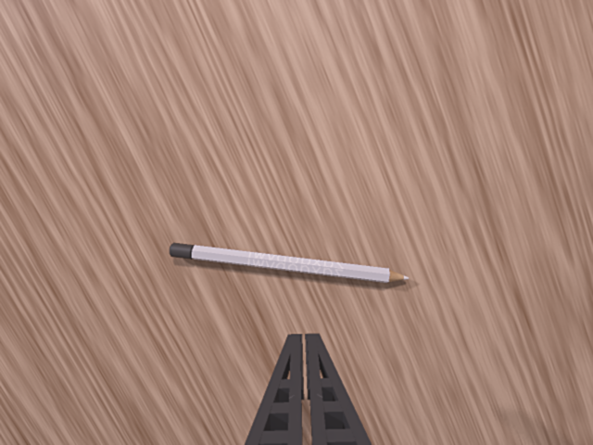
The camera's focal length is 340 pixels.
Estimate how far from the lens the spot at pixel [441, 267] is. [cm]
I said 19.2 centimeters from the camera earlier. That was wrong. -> 18.4 centimeters
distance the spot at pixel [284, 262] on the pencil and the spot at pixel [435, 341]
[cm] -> 9.8 centimeters
